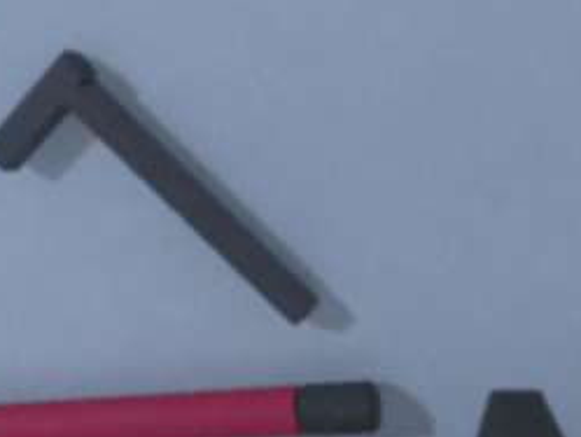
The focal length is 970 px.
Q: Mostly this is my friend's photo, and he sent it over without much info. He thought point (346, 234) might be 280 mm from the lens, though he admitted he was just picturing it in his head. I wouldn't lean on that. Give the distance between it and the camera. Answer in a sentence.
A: Along the camera's viewing axis, point (346, 234) is 150 mm out.
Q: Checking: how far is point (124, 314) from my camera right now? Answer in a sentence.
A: Measured from the camera, point (124, 314) is 162 mm away.
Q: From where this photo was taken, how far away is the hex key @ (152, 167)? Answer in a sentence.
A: The distance from the camera to the hex key @ (152, 167) is 144 mm.
